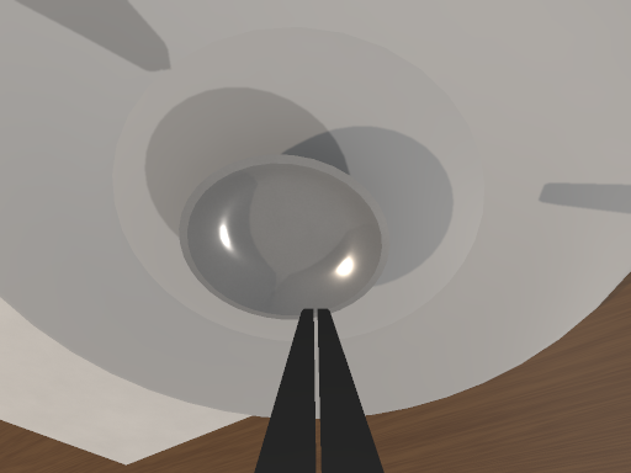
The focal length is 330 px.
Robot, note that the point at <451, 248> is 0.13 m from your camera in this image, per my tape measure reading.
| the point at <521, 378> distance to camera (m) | 0.193 |
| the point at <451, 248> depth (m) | 0.13 |
